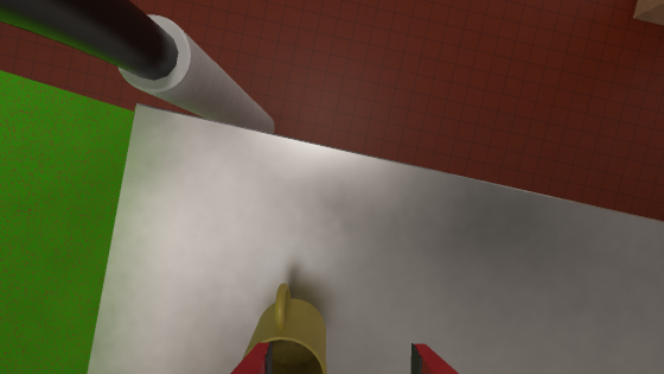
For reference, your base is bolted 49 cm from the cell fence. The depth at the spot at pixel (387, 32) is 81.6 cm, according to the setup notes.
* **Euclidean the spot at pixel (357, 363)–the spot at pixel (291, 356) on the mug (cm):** 6.3
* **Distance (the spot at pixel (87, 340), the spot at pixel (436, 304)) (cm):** 67.1
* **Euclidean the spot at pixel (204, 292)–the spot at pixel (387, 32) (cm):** 70.8
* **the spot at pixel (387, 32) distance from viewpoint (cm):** 81.6
